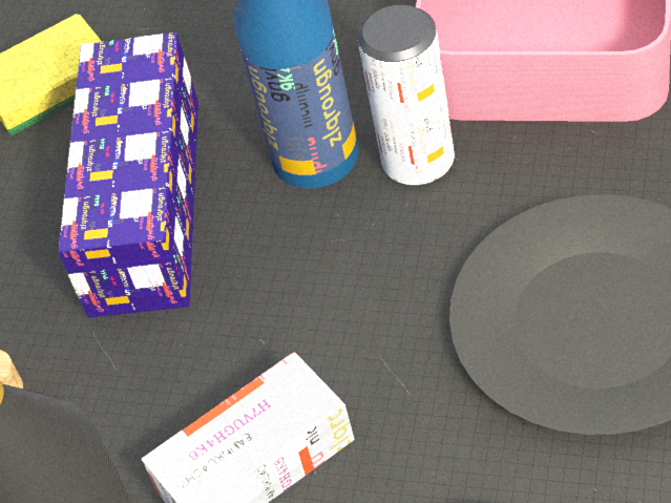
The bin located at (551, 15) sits 125.8 cm from the camera.
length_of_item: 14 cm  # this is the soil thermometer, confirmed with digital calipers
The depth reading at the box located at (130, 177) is 111.8 cm.
